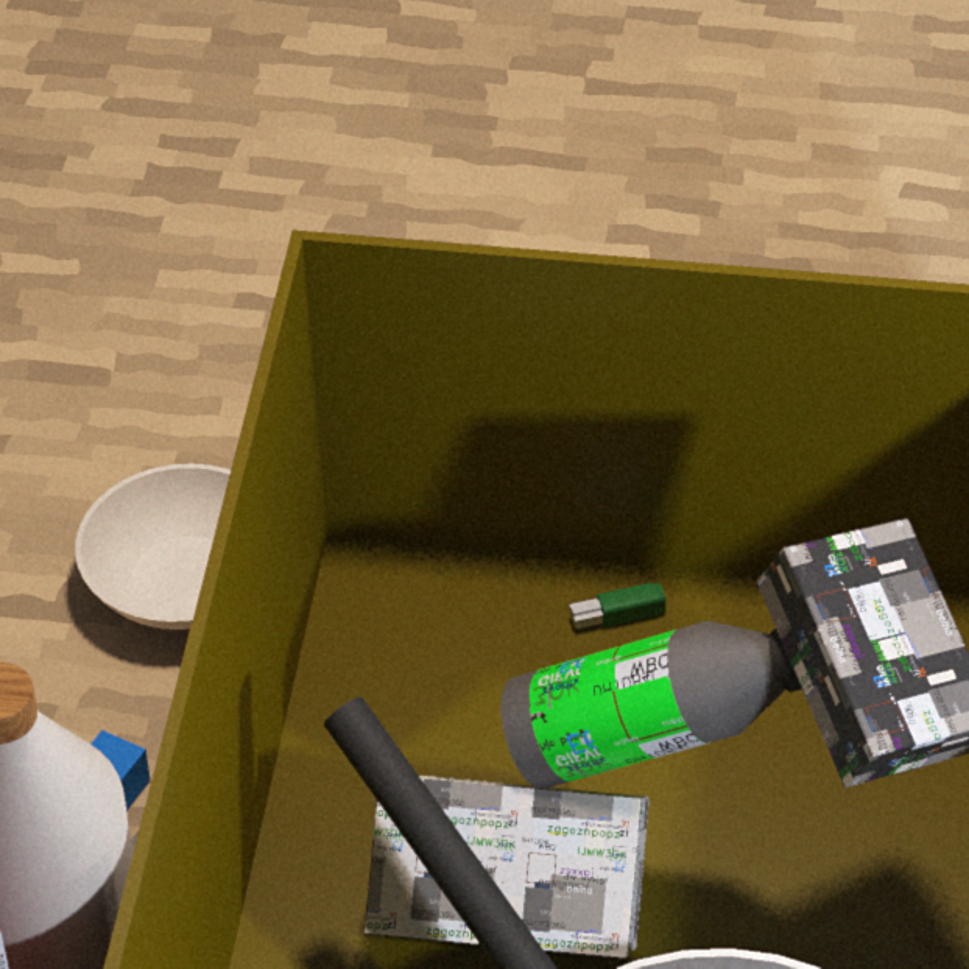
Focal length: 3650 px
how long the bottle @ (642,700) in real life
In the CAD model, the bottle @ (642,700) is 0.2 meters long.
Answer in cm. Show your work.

Physical size ≈ 20.0 cm (as stated)
No estimate is needed, so the answer is 20.0 cm.
